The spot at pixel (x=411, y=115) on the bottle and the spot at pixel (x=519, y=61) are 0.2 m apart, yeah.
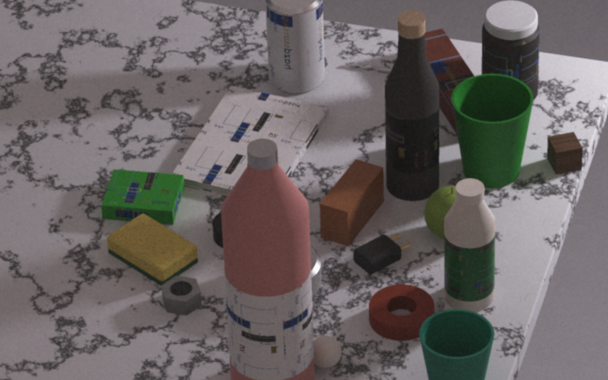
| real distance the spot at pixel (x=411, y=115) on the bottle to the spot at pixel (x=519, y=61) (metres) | 0.2 |
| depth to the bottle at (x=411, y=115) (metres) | 3.3 |
